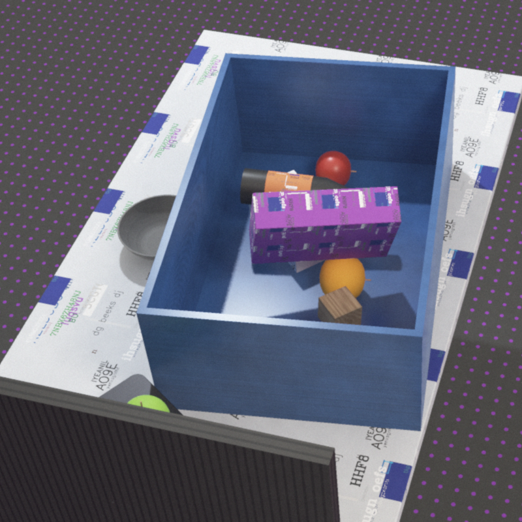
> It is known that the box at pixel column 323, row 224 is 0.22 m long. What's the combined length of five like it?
It works out to 1.1 m.
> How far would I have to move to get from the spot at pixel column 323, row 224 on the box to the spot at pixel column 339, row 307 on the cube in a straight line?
I get 0.13 m.
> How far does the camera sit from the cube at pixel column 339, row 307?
The depth is 1.77 m.
